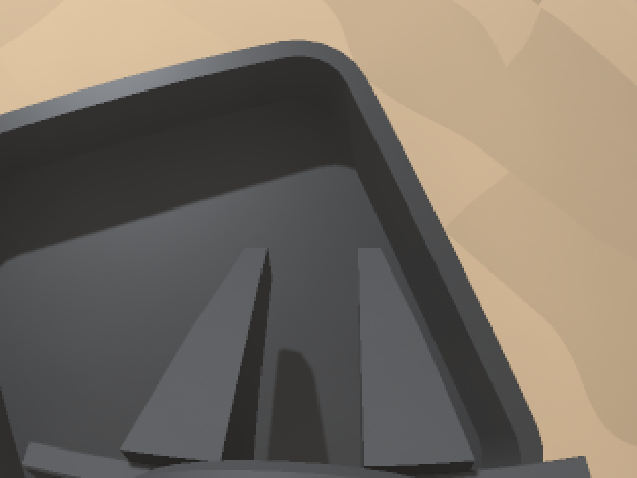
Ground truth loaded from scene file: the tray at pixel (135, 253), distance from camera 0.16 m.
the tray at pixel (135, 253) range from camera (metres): 0.16
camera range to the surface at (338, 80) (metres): 0.167
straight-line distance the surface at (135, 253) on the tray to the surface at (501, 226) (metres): 0.13
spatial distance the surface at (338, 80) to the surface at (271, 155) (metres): 0.035
